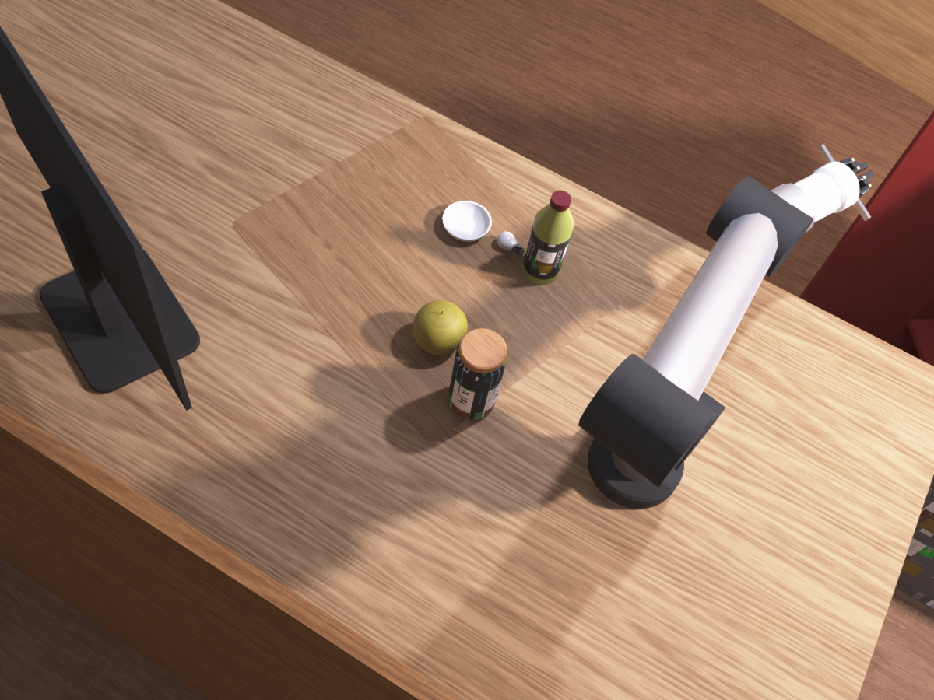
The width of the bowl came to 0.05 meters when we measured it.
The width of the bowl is 0.05 meters.
